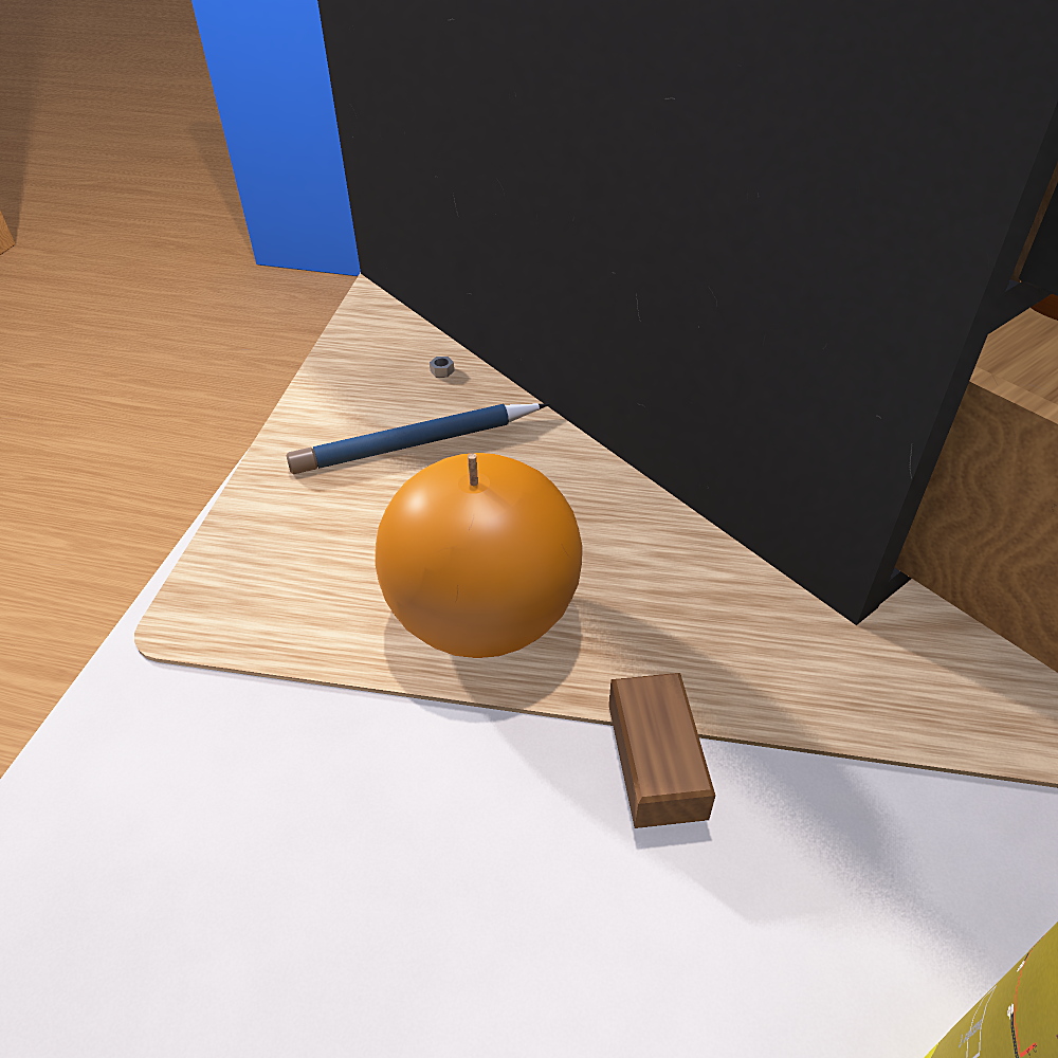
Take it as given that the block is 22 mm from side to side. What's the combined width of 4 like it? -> 88 mm
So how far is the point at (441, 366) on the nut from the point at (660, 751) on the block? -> ~216 mm
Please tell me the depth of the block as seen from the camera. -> ~240 mm
